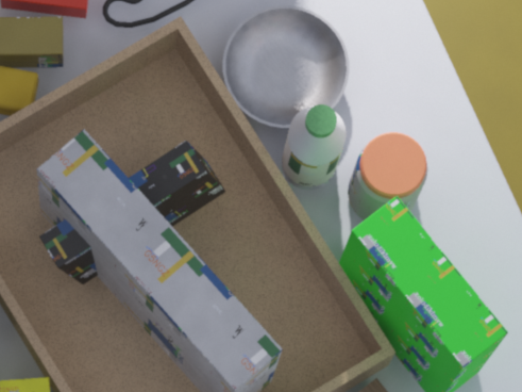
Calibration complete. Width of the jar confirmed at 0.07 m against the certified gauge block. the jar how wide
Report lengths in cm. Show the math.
Actual size = 7.0 cm (as stated)
So the width is 7.0 cm.
